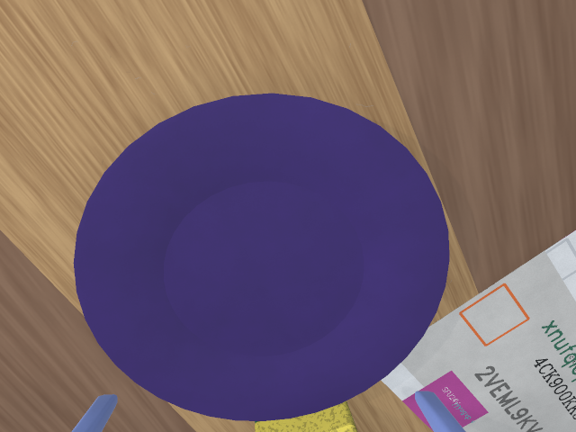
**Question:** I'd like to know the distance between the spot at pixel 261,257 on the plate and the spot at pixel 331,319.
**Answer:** 6.6 centimeters

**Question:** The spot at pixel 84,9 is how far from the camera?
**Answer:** 15.2 centimeters

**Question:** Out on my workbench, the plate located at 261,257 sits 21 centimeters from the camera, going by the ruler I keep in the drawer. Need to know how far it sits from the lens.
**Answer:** 21 centimeters

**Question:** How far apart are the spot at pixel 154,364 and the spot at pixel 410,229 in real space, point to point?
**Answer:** 18.1 centimeters

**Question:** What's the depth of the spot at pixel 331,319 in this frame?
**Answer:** 23.4 centimeters

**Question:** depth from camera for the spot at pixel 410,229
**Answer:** 20.6 centimeters

